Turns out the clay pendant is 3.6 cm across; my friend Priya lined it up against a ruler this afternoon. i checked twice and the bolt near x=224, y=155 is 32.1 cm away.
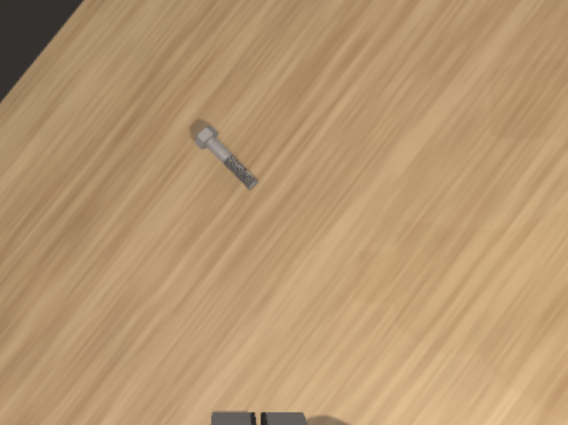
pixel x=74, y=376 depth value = 31.6 cm
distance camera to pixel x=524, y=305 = 31.4 cm
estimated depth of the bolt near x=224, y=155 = 32.1 cm
